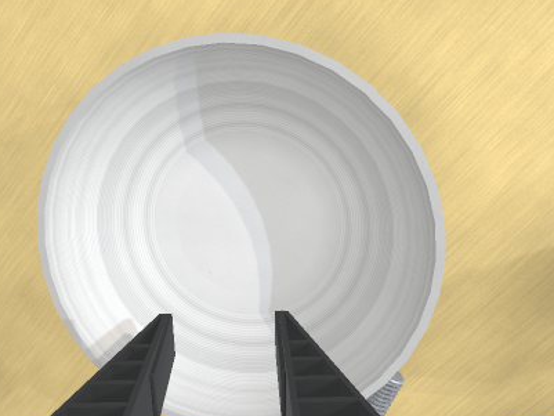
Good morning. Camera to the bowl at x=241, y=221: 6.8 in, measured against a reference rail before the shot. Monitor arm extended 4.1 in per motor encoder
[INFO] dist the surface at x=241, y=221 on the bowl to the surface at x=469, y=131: 3 in
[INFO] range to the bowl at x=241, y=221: 6.8 in
